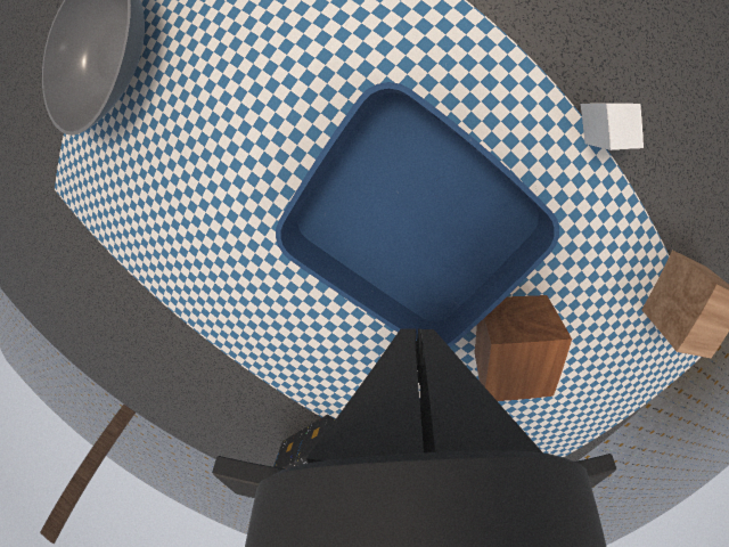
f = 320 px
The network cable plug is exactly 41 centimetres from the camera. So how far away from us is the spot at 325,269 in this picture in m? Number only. 0.209
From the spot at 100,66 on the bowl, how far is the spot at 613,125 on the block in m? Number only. 0.386
